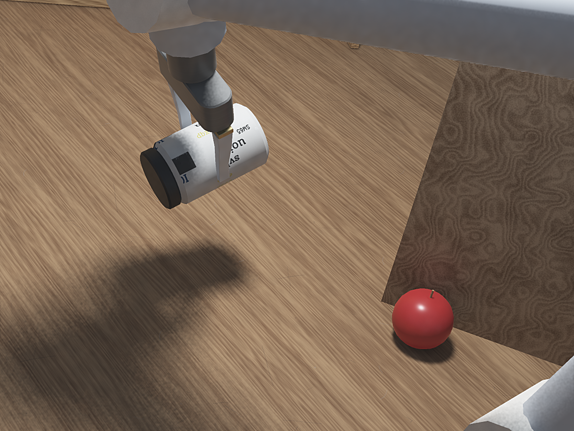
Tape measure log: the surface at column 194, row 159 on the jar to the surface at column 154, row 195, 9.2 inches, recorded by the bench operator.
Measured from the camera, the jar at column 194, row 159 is 37 inches away.
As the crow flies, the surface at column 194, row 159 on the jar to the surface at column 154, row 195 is 9.2 inches.
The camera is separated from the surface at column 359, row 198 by 49 inches.
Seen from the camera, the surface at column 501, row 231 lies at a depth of 39.4 inches.
